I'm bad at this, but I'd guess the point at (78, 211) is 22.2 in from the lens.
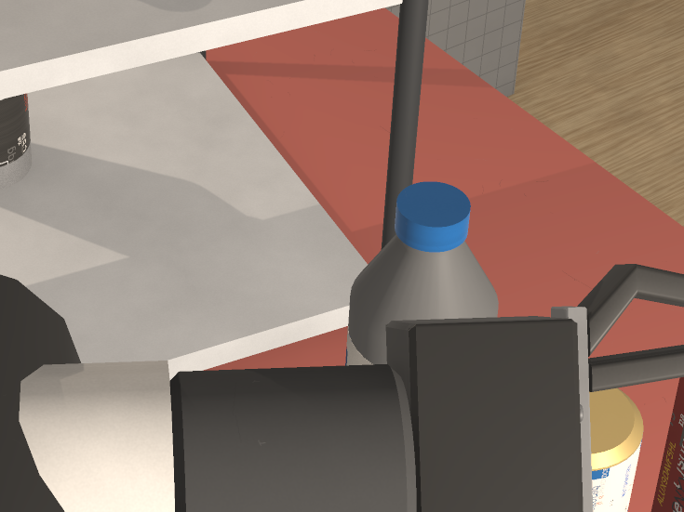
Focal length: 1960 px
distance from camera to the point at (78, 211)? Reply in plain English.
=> The camera sees the point at (78, 211) at a depth of 40.4 in.
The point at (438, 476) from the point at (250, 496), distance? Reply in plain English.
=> The point at (438, 476) and the point at (250, 496) are 2.1 in apart.
